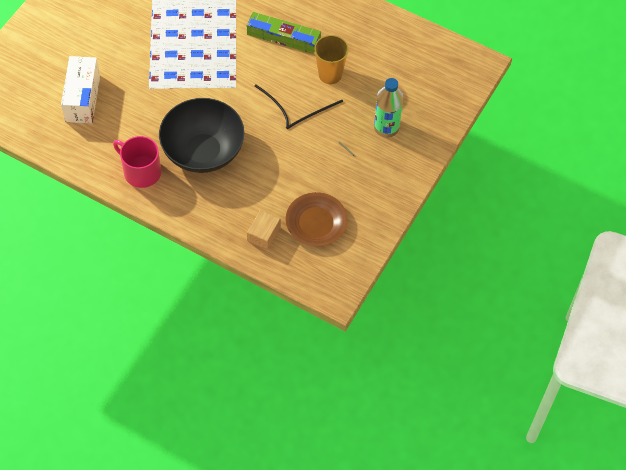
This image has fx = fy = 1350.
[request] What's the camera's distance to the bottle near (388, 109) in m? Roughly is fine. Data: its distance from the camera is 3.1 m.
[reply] 3.1 m
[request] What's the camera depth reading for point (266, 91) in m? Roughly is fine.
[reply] 3.3 m
